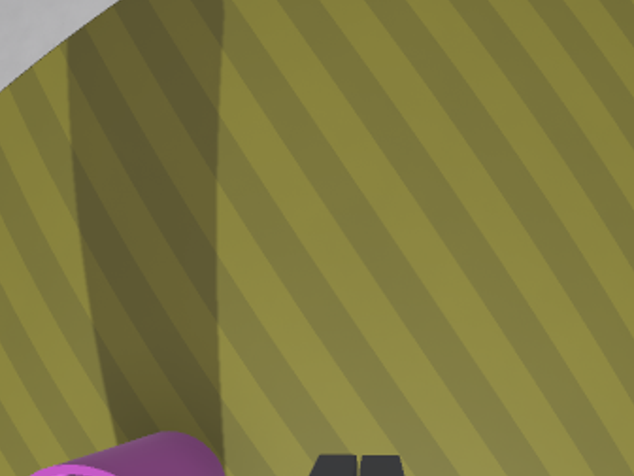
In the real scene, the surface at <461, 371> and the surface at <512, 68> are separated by 13.2 cm, point to point.
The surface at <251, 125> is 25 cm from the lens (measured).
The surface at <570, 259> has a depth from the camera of 23.5 cm.
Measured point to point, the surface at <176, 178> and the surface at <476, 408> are 15.6 cm apart.
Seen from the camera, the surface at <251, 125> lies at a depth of 25 cm.
